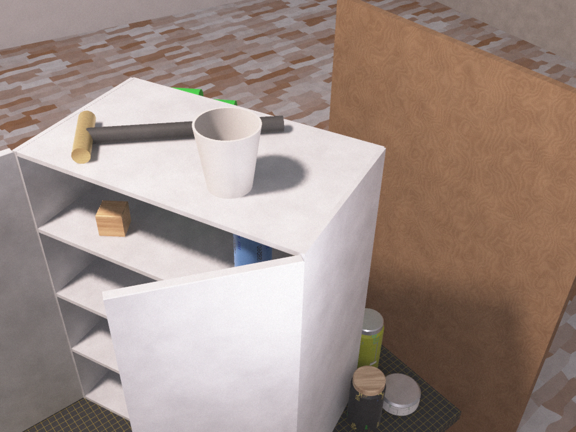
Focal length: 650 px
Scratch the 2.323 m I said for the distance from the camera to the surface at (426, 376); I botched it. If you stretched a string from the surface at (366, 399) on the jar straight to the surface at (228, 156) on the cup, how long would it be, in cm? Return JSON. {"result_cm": 60.5}
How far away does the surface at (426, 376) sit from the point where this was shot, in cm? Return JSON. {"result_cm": 186.8}
